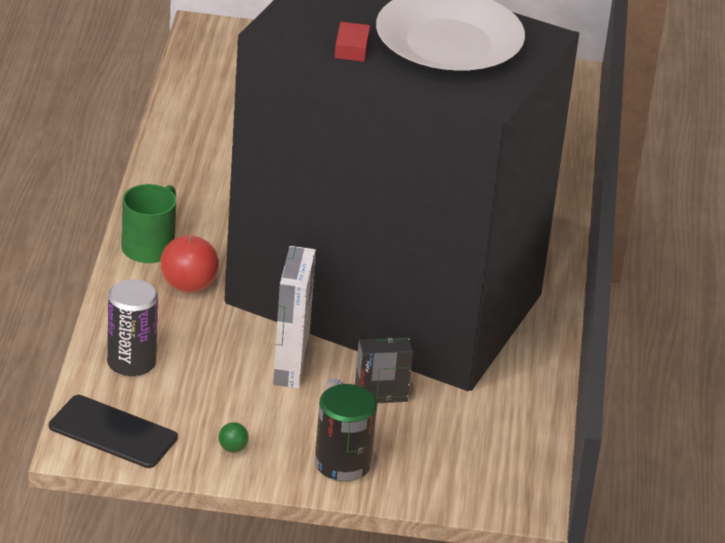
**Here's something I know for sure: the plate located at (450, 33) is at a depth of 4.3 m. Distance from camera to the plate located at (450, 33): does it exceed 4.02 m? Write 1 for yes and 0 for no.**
1

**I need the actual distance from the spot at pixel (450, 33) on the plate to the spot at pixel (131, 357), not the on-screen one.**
Roughly 0.76 m.

